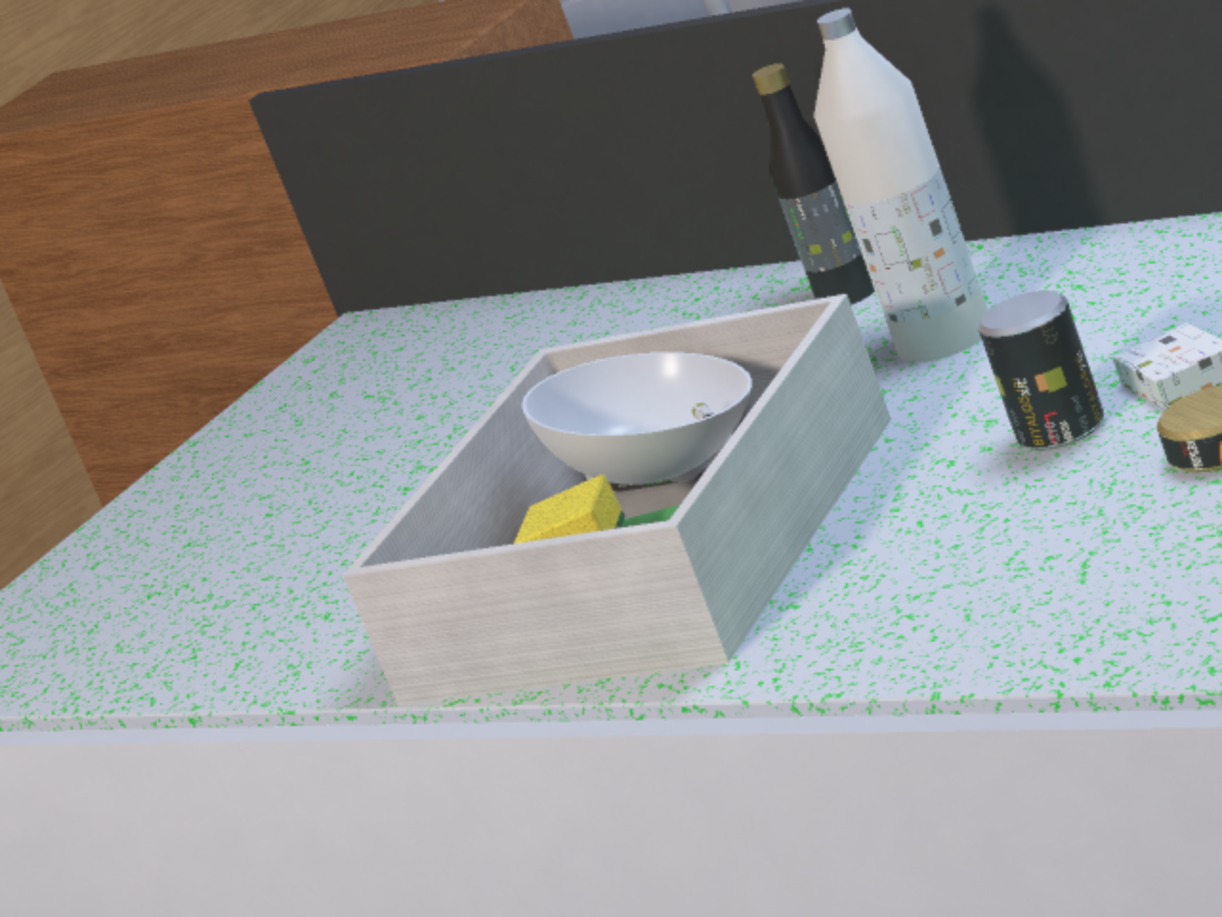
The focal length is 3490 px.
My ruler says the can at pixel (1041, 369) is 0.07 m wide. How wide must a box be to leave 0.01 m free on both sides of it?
That comes to 0.09 m.

